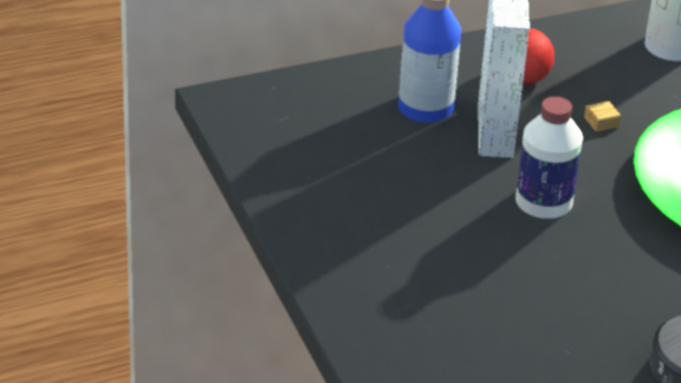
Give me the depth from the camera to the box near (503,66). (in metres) I'd estimate 1.69 metres.
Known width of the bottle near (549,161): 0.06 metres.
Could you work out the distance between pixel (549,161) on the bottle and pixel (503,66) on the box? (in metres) 0.12 metres
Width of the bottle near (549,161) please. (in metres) According to the information above, 0.06 metres.
